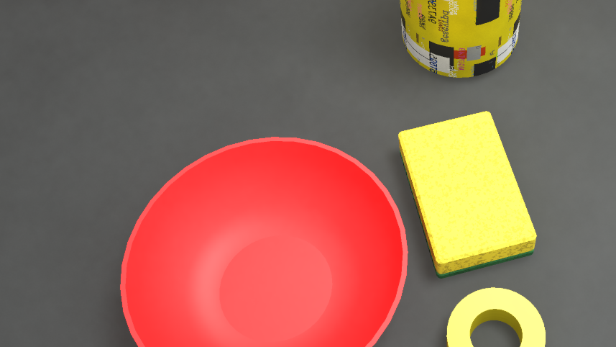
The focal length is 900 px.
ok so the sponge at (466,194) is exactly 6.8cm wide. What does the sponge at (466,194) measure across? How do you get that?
Real span = 6.8 cm (given)
Answer: 6.8 cm
